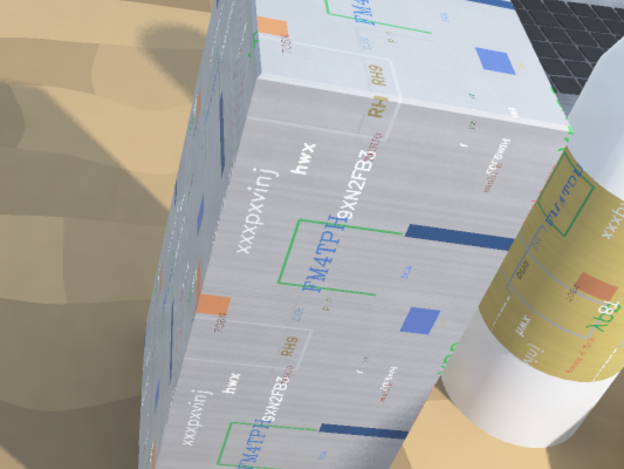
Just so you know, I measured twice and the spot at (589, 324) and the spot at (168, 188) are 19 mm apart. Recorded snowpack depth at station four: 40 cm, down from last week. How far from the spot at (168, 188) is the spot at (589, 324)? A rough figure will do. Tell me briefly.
About 19 cm, going by the photo. Is 19 mm a typo?
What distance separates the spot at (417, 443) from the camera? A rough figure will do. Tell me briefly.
The camera is 34 cm from the spot at (417, 443).
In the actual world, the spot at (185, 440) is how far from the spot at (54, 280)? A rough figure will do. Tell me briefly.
13 cm or so.
